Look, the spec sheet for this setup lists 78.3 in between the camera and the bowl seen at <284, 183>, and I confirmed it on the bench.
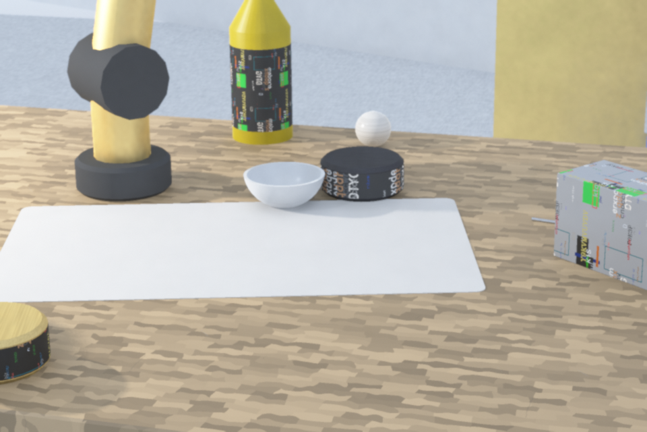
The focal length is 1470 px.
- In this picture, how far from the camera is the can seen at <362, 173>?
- Roughly 76.2 in.
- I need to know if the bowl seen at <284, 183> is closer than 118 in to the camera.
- Yes.
